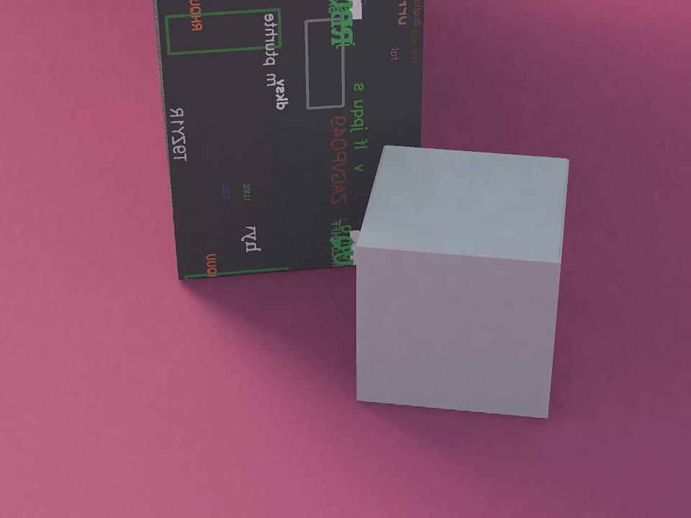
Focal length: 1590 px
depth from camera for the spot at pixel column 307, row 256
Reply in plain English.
I'd say 33.8 cm.

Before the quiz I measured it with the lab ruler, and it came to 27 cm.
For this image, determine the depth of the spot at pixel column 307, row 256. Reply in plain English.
It's 27 cm, as stated.

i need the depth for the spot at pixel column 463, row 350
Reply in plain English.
23.4 cm from the camera.

